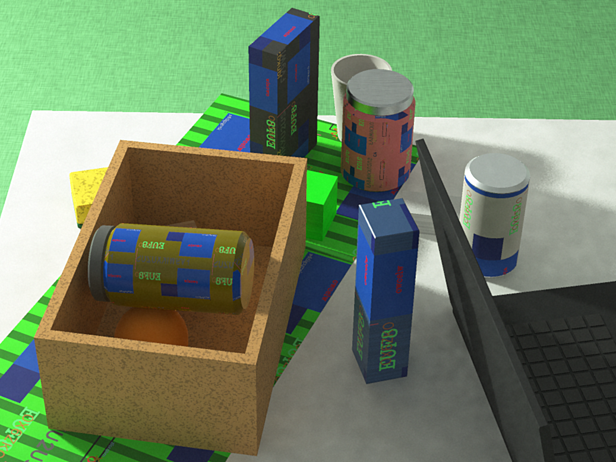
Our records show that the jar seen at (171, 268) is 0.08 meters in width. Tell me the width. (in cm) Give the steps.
Actual size = 8.0 cm (your figure)
There's nothing to calculate: the width is 8.0 cm.
